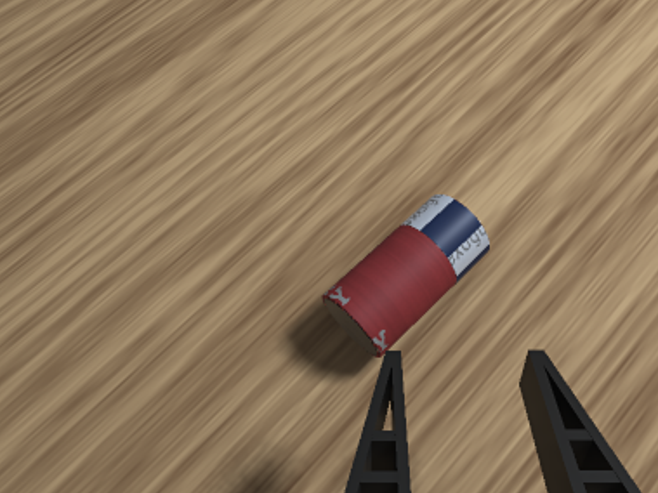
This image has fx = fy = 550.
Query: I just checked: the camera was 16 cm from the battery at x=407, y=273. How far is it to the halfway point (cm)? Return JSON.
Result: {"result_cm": 8}
